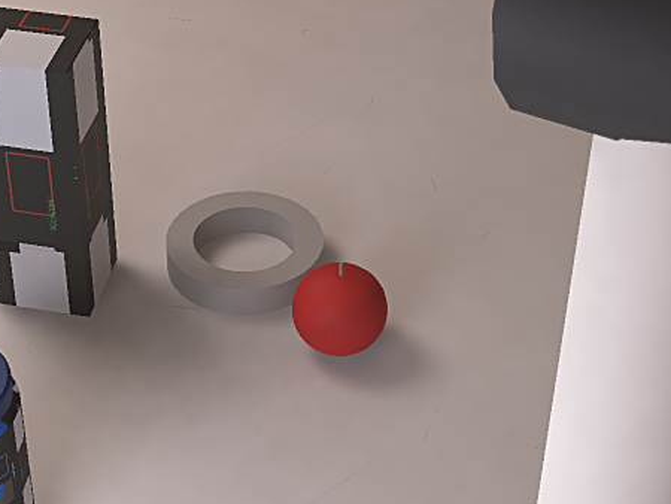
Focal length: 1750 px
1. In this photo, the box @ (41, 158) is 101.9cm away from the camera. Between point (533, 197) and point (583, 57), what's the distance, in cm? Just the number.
85.4
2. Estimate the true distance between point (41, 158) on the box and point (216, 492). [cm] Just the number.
22
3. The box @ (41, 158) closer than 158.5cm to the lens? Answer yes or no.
Yes
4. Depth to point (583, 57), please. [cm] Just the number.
34.6
